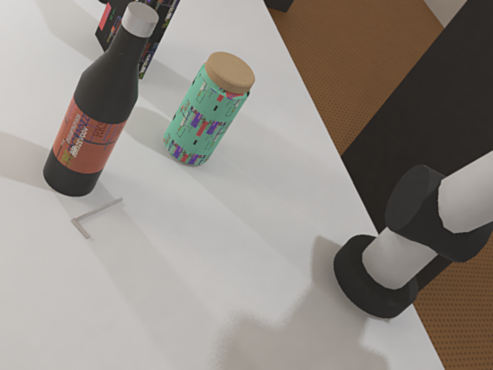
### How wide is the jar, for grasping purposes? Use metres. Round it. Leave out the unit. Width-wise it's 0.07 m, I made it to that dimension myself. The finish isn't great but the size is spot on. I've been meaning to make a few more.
0.07

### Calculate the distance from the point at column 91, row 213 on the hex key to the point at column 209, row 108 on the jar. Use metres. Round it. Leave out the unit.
0.2

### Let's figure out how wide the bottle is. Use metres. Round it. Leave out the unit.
0.06

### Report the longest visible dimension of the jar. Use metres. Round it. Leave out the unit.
0.16

